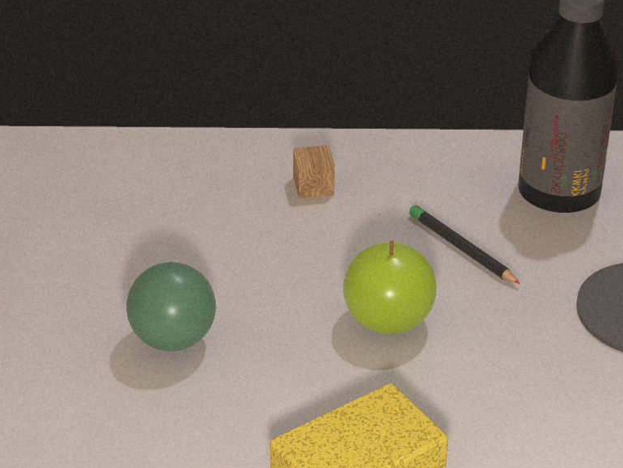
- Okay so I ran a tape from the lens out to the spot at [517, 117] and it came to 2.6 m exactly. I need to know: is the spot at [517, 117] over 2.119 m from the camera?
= yes
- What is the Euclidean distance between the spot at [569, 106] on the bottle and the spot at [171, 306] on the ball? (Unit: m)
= 0.317
